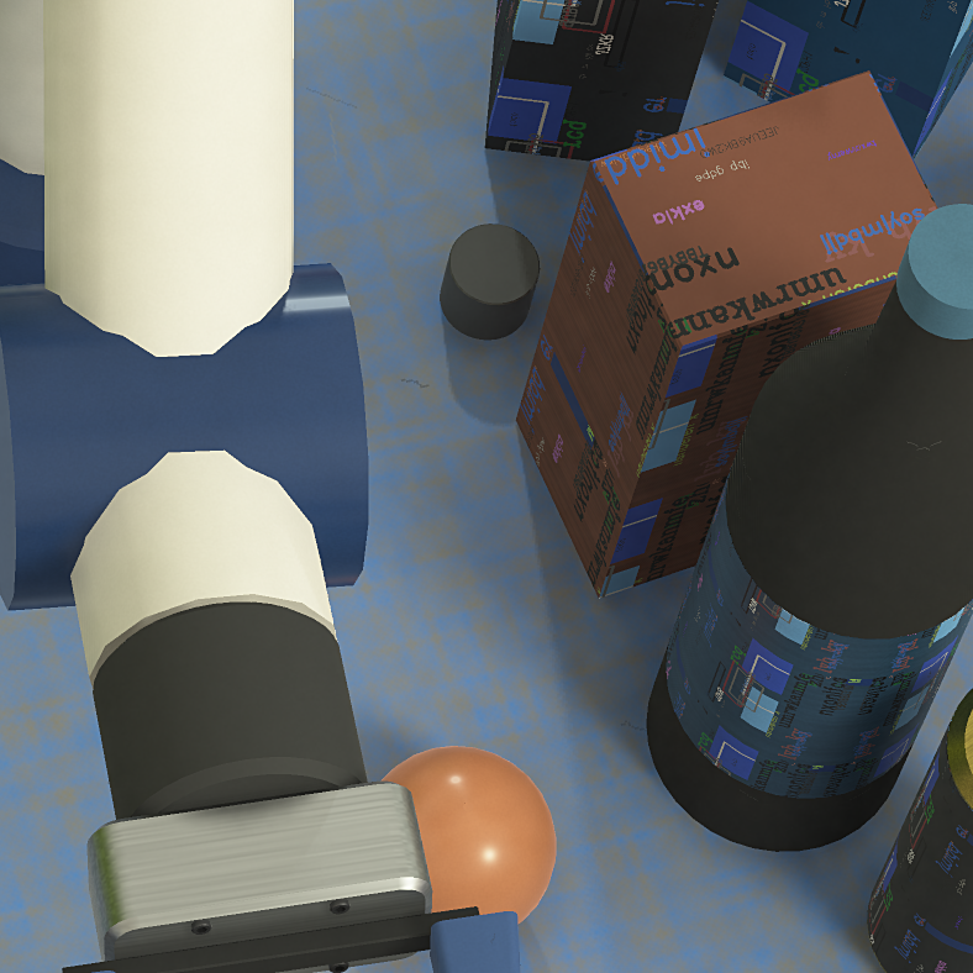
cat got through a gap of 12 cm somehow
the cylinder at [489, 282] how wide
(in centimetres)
3 cm.

